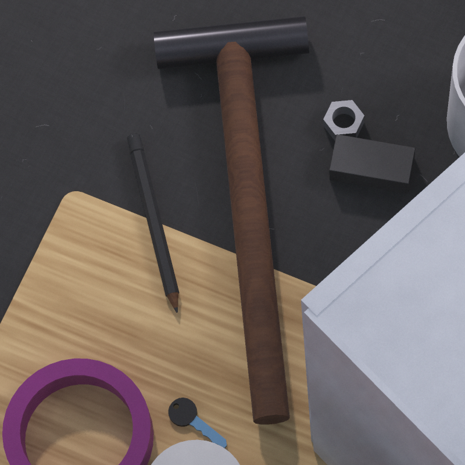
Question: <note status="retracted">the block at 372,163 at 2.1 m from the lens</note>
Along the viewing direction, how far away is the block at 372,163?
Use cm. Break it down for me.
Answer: Physical size ~ 5.7 cm
Endpoints: (332, 157), (411, 170)
Apparent size = sqrt((411 - 332)**2 + (170 - 157)**2) = 80 px
Focal length ~ 2090 px
Distance = focal length * physical size / apparent size = 2090 * 5.7 / 80 = 148.9 cm
